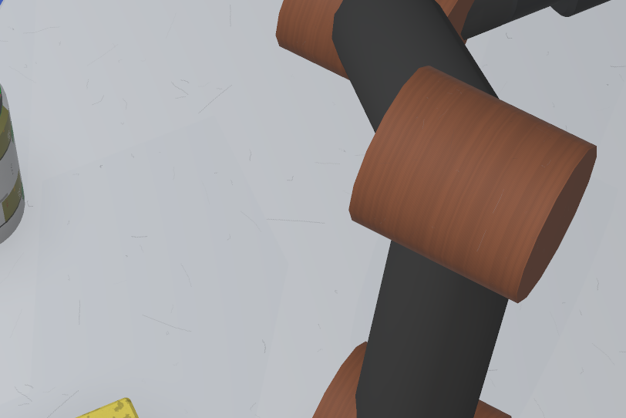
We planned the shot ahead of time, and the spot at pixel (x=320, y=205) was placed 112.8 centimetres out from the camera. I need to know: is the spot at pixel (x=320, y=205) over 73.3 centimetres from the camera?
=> Yes.
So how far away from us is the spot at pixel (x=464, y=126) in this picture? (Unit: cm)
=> About 84.6 centimetres.
